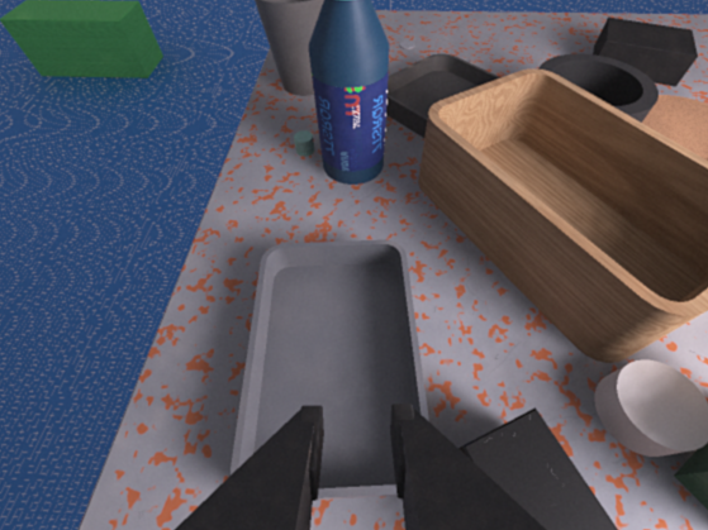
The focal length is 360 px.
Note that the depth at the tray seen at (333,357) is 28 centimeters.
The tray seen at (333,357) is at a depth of 28 centimeters.
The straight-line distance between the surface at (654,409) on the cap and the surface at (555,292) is 9 centimeters.
